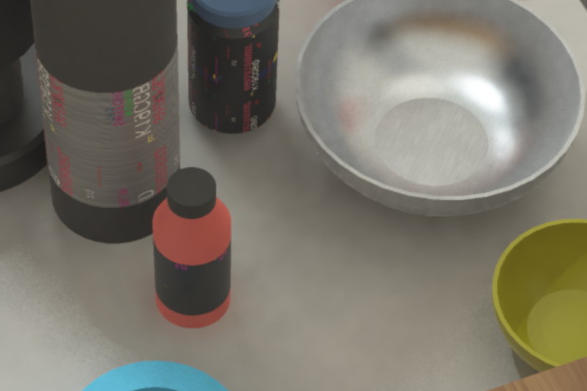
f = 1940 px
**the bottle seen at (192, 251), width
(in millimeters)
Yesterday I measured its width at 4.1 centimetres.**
41mm.

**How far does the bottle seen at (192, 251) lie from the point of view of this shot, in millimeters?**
Approximately 1015mm.

